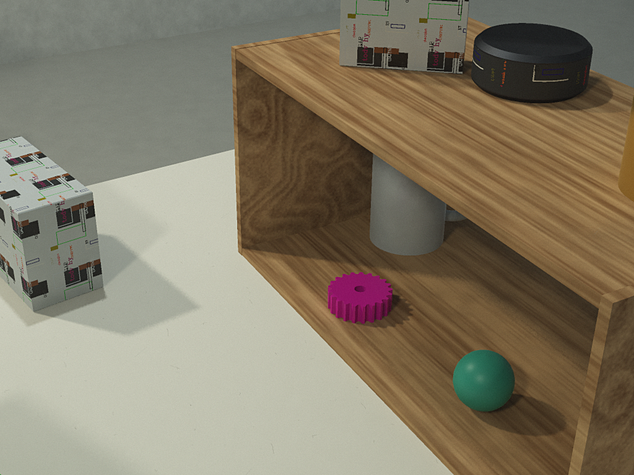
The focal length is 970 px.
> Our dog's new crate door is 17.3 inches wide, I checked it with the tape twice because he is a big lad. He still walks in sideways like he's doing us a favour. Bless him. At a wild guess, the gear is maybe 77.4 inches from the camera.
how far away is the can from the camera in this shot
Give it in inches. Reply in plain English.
The z-distance from the camera to the can is 26.5 inches.
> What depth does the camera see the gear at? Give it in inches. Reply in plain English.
The z-distance from the camera to the gear is 30.6 inches.
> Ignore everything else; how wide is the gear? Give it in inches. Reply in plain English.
The physical width of the gear comes out to 2 inches.
